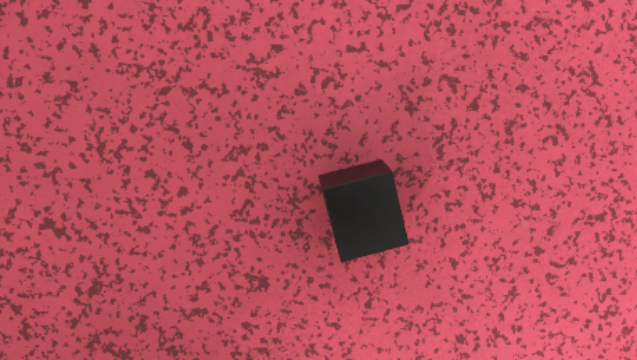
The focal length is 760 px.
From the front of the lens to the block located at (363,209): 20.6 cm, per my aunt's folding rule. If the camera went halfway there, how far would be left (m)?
0.103 m
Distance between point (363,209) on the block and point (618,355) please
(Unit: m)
around 0.107 m
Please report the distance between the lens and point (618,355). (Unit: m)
around 0.242 m
